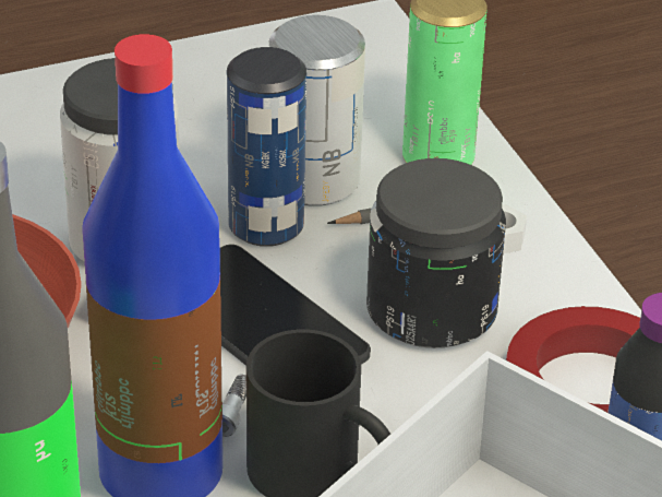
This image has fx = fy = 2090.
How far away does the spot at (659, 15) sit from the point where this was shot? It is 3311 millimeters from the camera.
3311 millimeters
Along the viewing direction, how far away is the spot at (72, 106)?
Roughly 1354 millimeters
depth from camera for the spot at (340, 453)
Roughly 1239 millimeters
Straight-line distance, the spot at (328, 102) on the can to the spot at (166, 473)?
Roughly 322 millimeters
